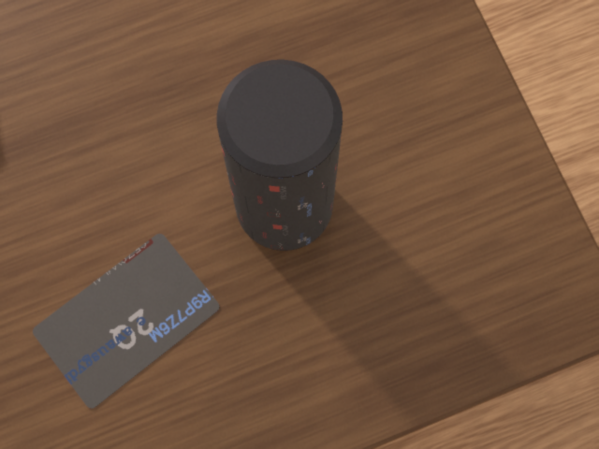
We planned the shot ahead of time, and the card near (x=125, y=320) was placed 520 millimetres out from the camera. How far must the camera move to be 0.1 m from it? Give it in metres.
0.42 m
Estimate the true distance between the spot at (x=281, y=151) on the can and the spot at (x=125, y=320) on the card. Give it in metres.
0.164 m
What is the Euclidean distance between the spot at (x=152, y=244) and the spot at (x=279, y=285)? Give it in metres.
0.072 m
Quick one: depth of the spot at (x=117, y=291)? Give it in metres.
0.524 m
